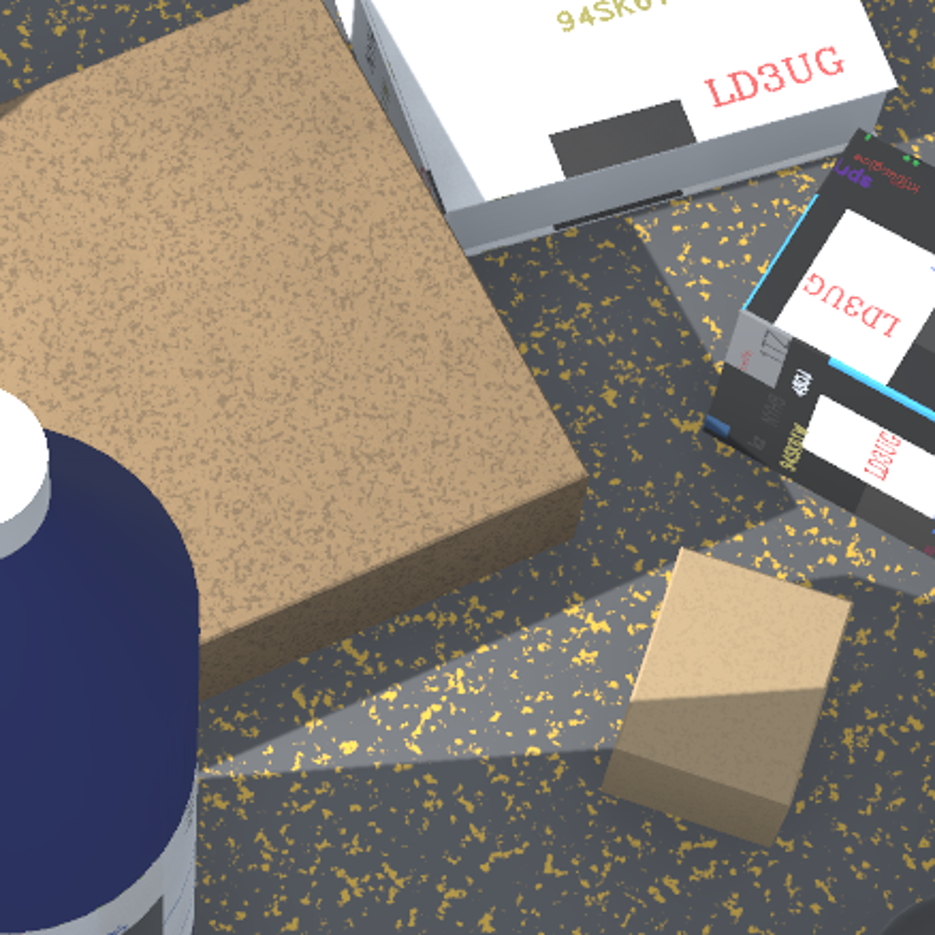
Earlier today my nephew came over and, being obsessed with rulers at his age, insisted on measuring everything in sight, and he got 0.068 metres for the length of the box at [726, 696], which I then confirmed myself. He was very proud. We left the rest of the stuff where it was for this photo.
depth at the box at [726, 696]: 0.974 metres.
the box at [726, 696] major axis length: 0.068 metres.
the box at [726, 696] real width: 0.048 metres.
